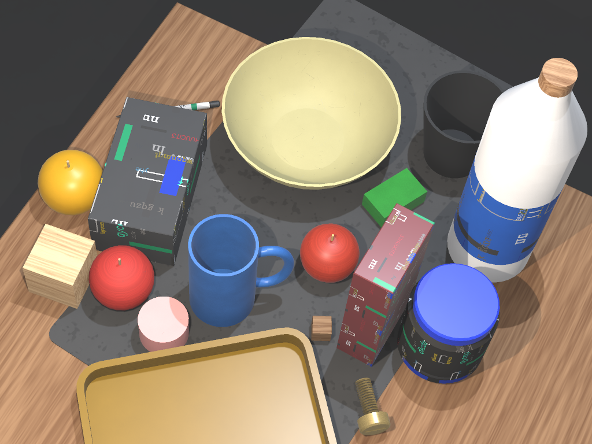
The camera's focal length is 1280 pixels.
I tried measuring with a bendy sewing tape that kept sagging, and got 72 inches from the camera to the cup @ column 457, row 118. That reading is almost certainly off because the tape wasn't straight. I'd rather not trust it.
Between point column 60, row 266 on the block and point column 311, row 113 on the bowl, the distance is 13 inches.
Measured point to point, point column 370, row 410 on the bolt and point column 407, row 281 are 5 inches apart.
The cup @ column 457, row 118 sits 55 inches from the camera.
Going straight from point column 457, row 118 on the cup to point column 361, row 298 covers 13 inches.
